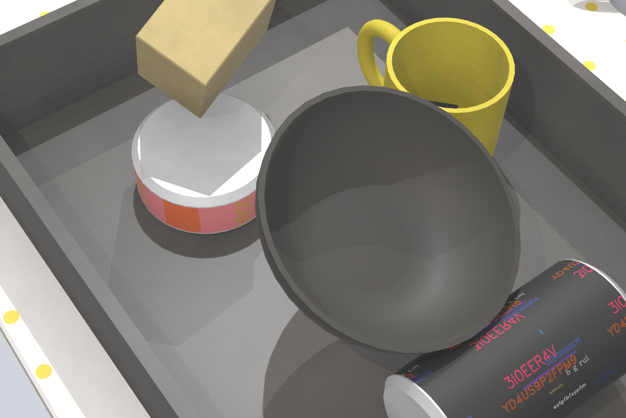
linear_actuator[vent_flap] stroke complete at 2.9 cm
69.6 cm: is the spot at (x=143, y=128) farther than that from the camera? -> no
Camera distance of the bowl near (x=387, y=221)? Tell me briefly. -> Somewhere near 54.9 cm.
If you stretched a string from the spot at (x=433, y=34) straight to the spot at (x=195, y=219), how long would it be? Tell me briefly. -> Approximately 17.2 cm.
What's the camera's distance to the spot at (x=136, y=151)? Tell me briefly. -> The spot at (x=136, y=151) sits about 59.4 cm away.
